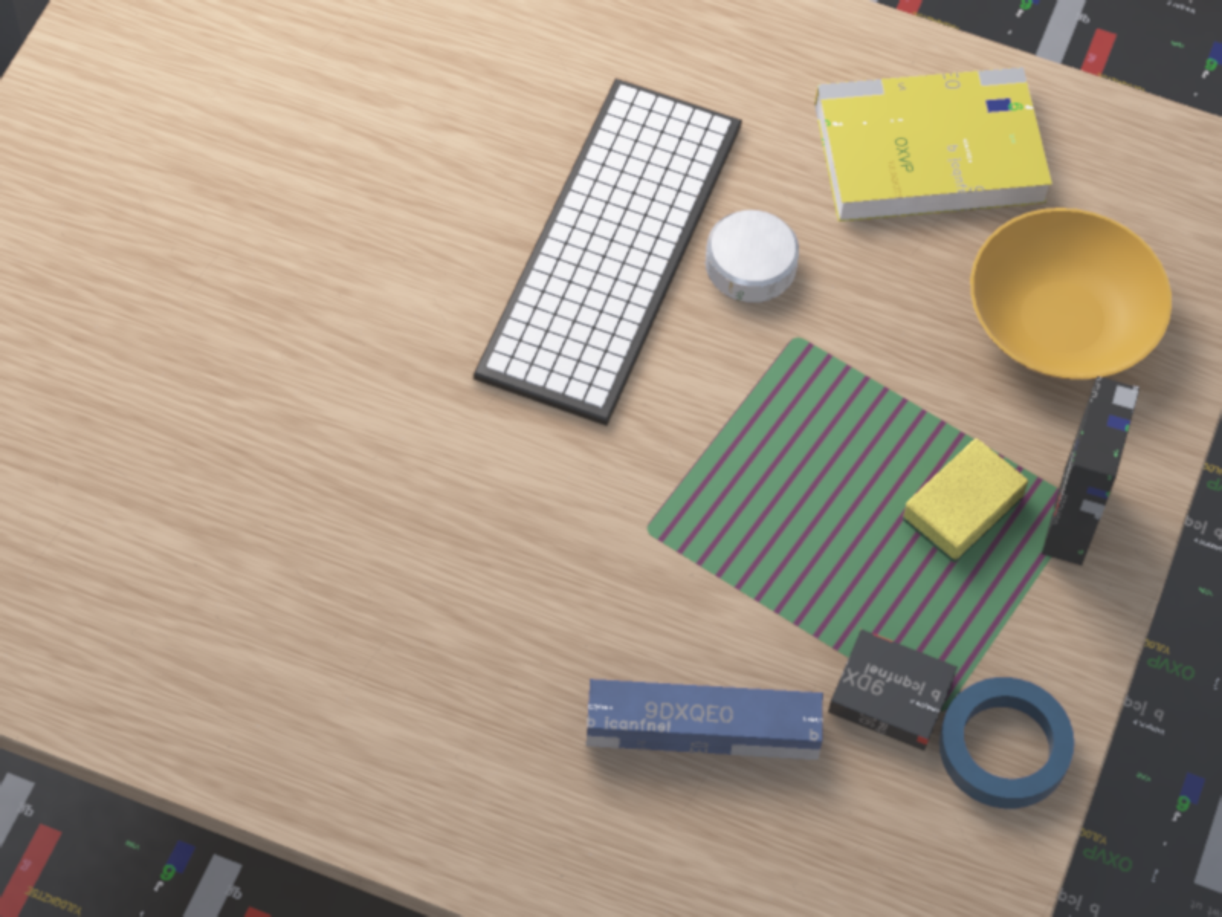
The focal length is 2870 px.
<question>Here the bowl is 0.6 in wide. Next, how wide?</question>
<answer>0.6 in can't be right. It looks like about 0.6 feet.</answer>
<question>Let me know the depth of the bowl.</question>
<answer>approximately 8.7 feet</answer>
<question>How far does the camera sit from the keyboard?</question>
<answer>approximately 8.7 feet</answer>
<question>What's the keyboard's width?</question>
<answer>approximately 0.4 feet</answer>
